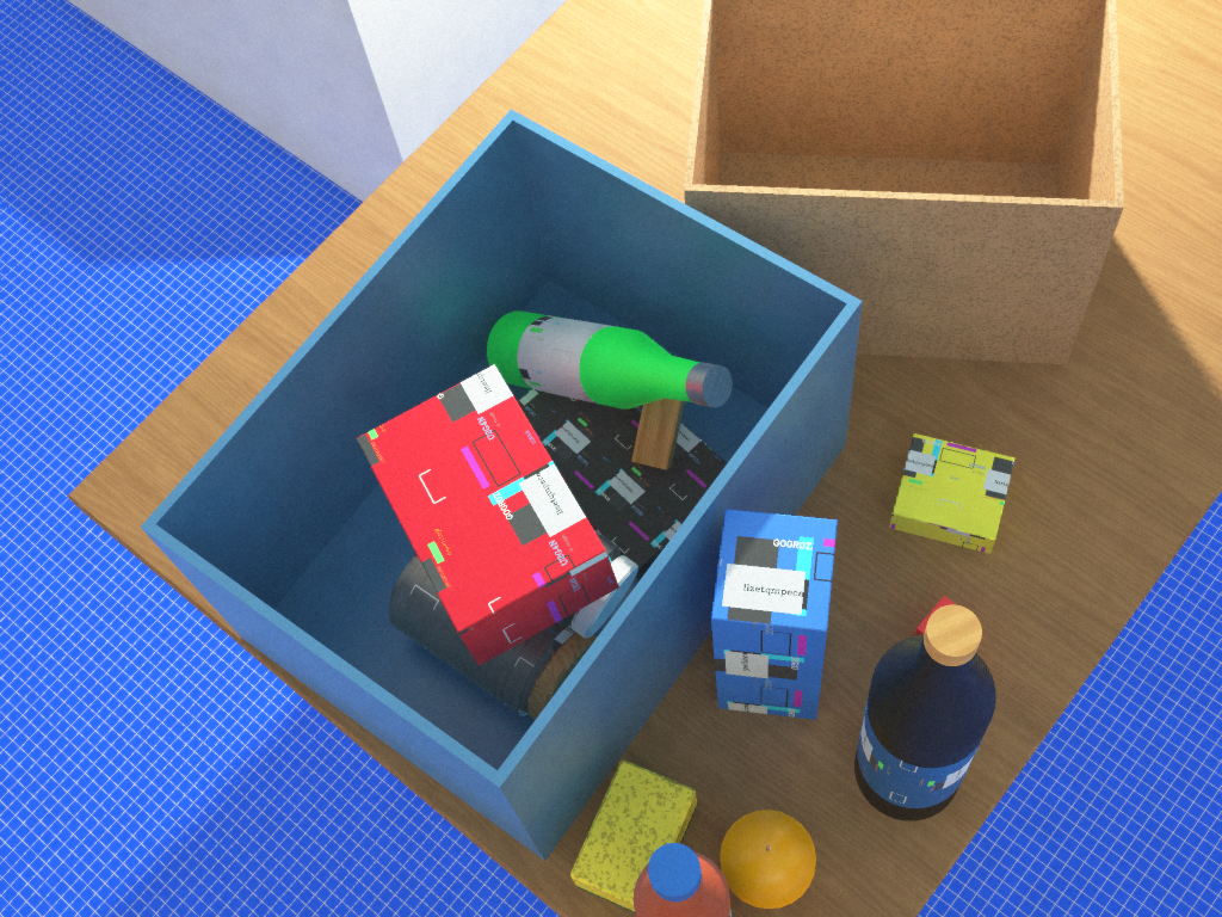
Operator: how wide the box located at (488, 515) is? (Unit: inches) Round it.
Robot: 4
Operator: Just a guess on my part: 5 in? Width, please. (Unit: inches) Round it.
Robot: 4
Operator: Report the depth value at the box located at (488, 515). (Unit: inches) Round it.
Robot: 40
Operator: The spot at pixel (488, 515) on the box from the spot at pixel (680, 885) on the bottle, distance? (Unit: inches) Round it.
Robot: 11
